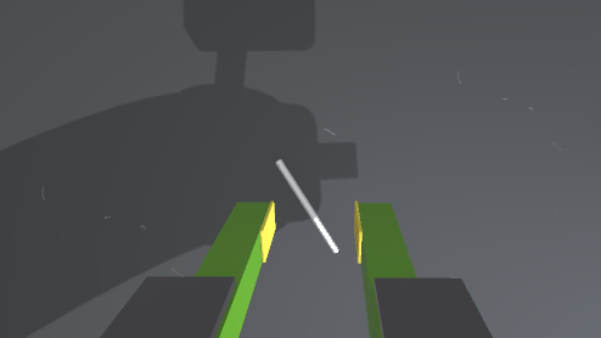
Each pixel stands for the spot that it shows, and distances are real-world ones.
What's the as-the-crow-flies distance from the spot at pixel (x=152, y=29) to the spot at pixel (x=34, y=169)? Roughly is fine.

10 cm

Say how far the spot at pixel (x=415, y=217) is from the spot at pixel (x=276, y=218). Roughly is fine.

8 cm

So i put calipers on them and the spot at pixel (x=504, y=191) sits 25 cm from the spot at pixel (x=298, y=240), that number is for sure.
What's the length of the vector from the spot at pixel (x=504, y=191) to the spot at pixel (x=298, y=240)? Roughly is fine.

25 cm

